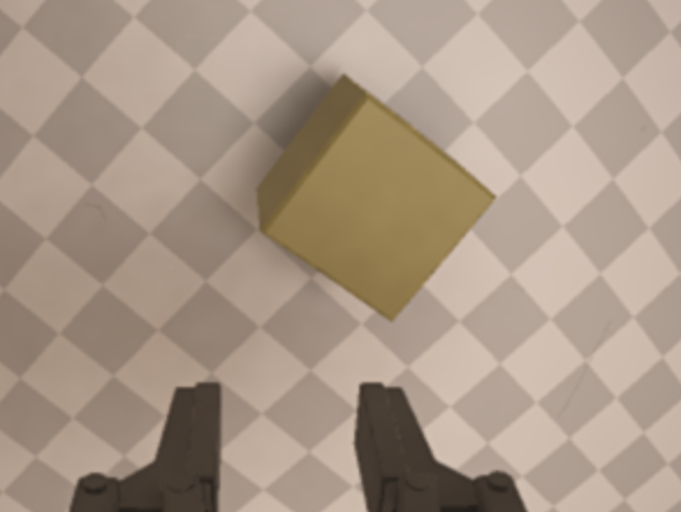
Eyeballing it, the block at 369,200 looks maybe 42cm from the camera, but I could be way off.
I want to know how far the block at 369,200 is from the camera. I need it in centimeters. 19.7 centimeters
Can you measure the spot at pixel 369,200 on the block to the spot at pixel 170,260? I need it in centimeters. 8 centimeters
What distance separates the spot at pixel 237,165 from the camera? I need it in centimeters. 23.6 centimeters
